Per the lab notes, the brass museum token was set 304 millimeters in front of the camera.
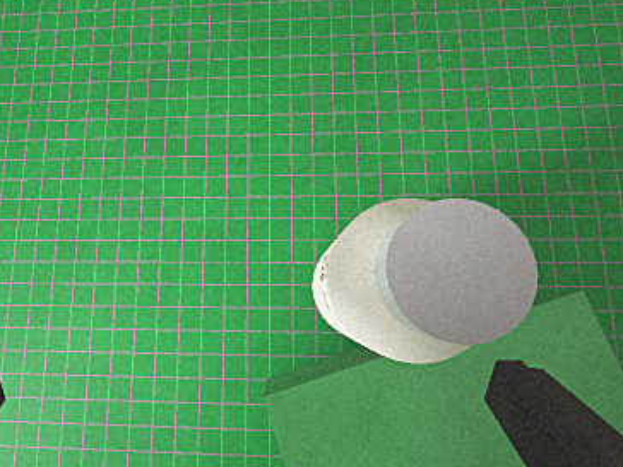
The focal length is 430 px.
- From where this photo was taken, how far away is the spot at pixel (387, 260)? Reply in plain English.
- 94 millimeters from the camera.
